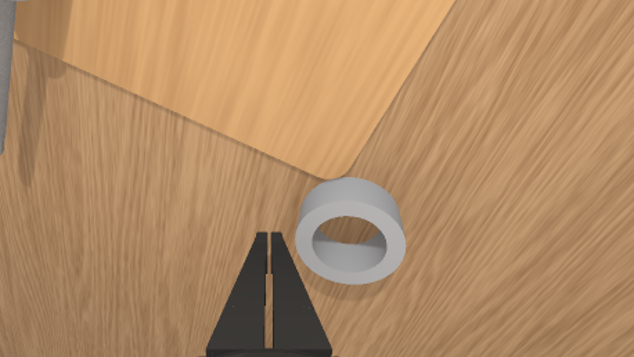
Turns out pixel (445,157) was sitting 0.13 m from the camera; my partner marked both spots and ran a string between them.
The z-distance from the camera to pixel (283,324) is 0.09 m.
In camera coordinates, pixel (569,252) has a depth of 0.15 m.
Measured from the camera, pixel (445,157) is 0.13 m away.
